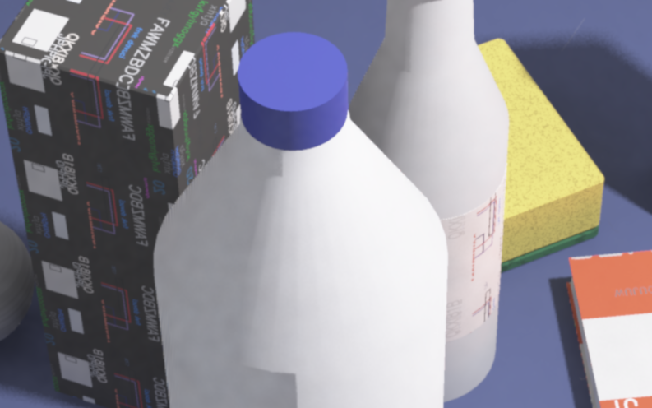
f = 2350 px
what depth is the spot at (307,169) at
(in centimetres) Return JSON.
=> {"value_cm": 65}
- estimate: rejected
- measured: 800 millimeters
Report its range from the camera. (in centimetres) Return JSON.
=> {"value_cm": 80}
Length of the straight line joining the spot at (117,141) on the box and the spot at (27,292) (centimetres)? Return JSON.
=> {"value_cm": 18.9}
